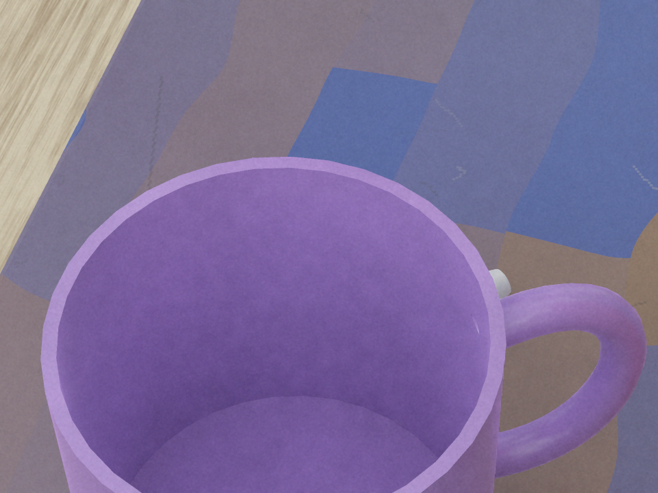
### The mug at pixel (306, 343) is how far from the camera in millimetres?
460 mm

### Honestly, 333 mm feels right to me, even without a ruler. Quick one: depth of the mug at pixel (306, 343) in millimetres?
460 mm

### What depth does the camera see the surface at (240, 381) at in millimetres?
470 mm

